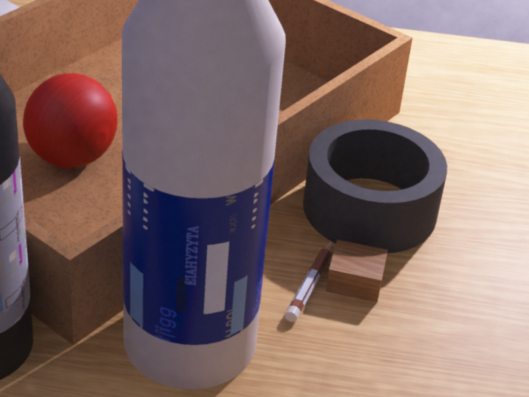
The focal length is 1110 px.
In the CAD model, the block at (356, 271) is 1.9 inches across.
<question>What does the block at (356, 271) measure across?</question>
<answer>1.9 inches</answer>
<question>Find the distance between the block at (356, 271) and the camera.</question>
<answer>40.7 inches</answer>
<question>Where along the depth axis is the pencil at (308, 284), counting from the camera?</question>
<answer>41 inches</answer>
